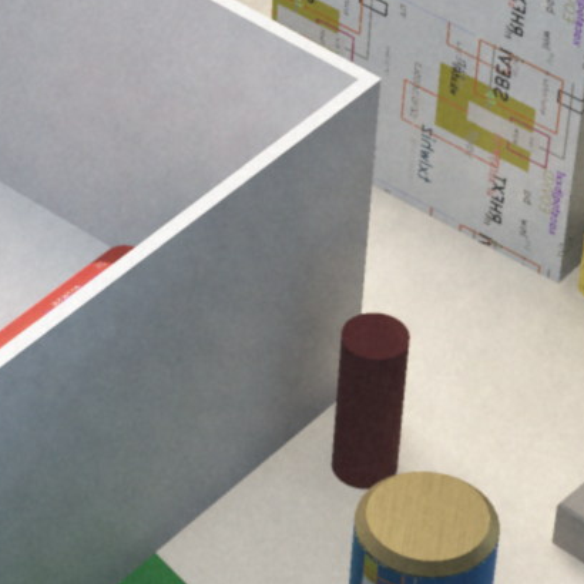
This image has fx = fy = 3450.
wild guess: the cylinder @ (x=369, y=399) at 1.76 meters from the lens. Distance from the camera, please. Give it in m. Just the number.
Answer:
1.41
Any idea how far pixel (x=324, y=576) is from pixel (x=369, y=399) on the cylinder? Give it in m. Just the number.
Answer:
0.07
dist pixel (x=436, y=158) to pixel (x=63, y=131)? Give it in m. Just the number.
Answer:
0.17
